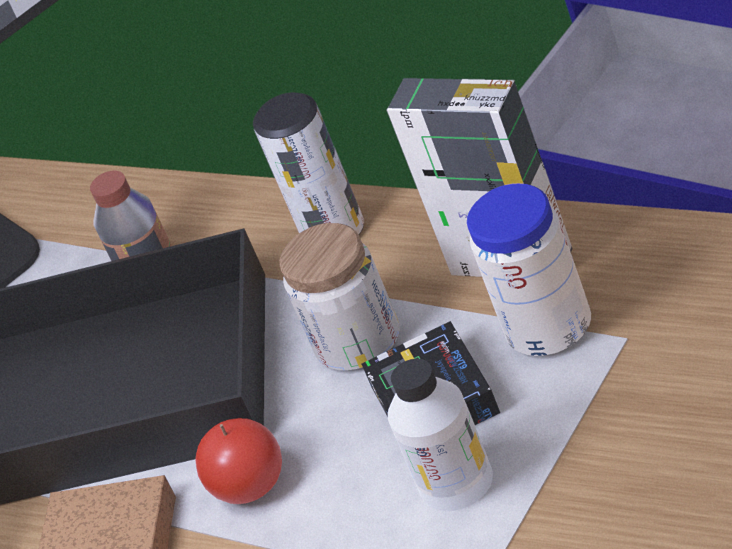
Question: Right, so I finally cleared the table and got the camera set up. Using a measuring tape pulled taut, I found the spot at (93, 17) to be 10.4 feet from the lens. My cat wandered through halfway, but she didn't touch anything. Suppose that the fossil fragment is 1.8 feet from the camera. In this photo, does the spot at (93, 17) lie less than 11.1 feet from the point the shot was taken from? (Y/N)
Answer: Y

